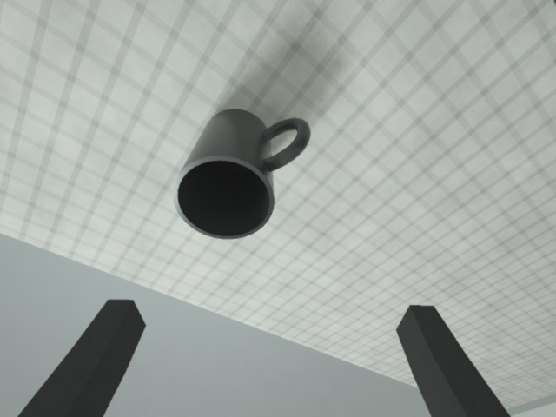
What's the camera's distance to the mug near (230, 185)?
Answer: 24.6 cm
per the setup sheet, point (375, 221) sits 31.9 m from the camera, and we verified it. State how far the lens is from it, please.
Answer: About 31.9 cm, going by the photo. Is 31.9 m a typo?
